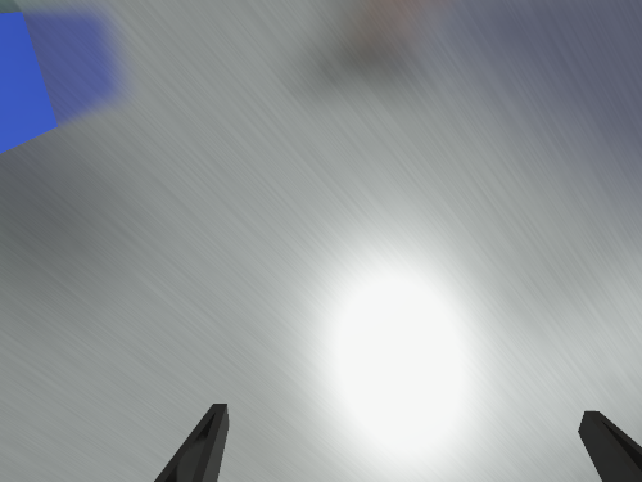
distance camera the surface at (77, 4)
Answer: 23.1 cm
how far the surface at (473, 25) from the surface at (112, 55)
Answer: 18.7 cm
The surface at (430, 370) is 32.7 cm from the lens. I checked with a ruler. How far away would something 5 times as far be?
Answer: 163.5 cm
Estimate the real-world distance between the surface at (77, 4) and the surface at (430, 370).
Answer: 30.3 cm
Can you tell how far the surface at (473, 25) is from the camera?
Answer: 22.1 cm
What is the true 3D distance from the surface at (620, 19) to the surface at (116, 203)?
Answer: 28.3 cm
